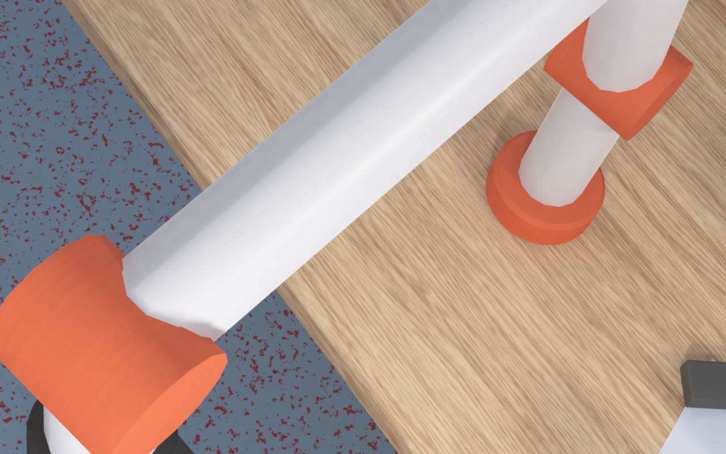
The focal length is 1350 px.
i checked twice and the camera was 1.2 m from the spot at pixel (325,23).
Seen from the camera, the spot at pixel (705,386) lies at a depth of 1.08 m.
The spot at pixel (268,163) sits 0.61 m from the camera.
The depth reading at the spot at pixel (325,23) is 1.2 m.
